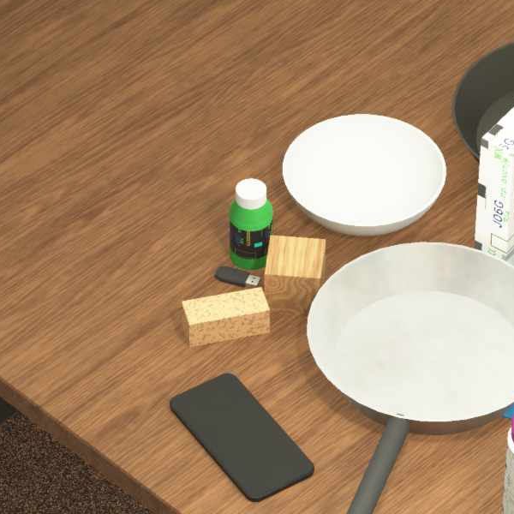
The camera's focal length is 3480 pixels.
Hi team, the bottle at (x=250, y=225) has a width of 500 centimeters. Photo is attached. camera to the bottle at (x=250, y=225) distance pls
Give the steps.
500 centimeters can't be right, so I'll go by the picture.
True size ≈ 4.1 cm
Edges: (230, 224), (271, 224)
Apparent size = 271 - 230 = 41 px
Depth = focal length · true size / apparent size = 3480 · 4.1 / 41 = 348.0 cm
